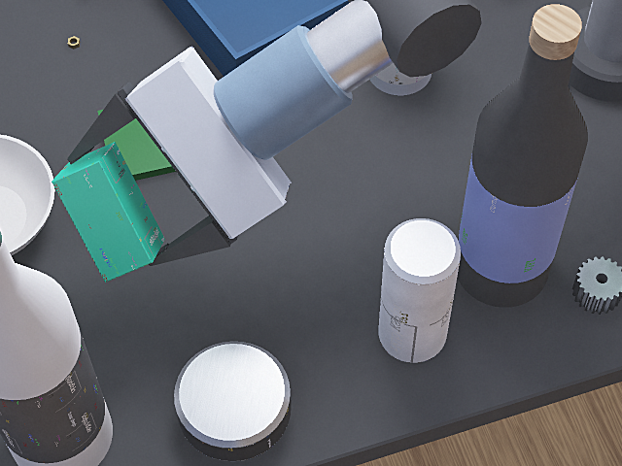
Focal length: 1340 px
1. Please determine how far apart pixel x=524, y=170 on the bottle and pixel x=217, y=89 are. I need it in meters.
0.217 m
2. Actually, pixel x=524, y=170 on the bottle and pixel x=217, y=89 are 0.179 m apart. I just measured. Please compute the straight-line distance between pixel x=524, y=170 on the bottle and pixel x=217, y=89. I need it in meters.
0.179 m
